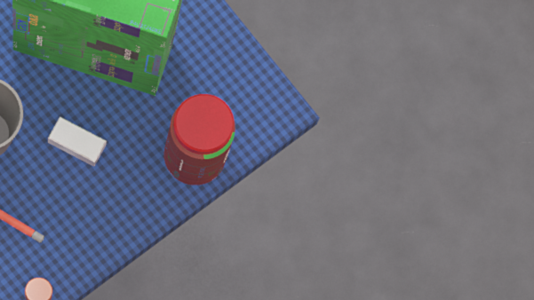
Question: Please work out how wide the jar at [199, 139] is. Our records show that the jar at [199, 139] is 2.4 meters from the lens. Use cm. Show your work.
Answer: Distance from the camera = 240.0 cm, as given
Endpoints: (169, 129), (229, 149)
Span in the image = √((229 - 169)² + (149 - 129)²) = 63 px
Focal length ≈ 2350 px
Real span = distance from the camera · span in the image / focal length = 240.0 · 63 / 2350 = 6.4 cm
